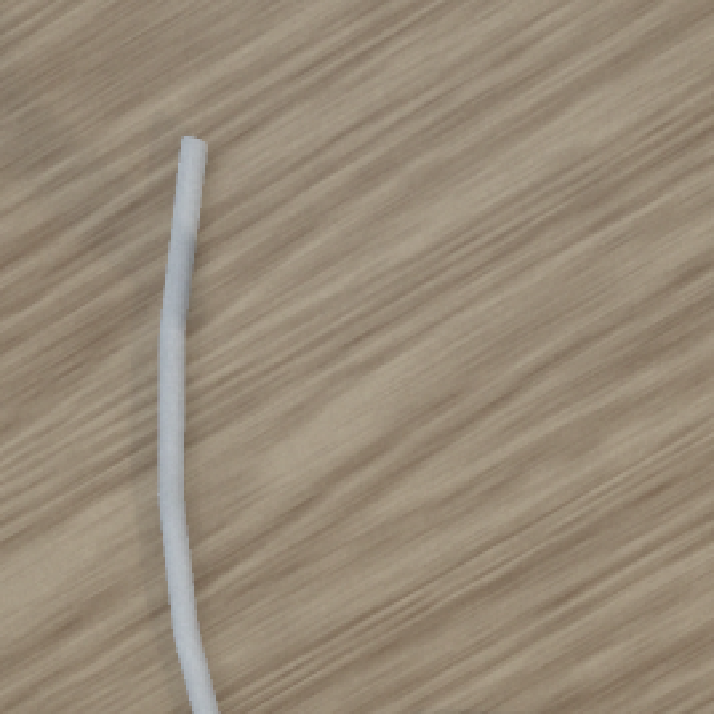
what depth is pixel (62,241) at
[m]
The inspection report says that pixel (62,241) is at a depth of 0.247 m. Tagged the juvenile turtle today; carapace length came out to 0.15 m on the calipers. 0.247
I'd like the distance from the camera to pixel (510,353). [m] 0.216
